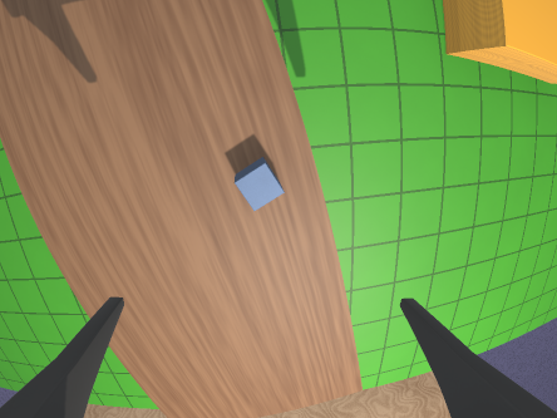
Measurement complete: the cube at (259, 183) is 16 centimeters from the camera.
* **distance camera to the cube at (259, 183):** 16 centimeters
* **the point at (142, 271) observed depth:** 19 centimeters
